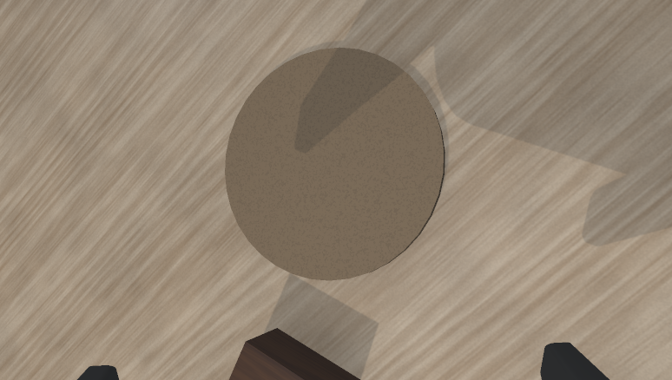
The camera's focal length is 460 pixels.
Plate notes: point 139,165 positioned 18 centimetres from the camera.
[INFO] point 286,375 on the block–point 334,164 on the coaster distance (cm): 7
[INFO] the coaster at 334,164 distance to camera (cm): 15
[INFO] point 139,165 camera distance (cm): 18
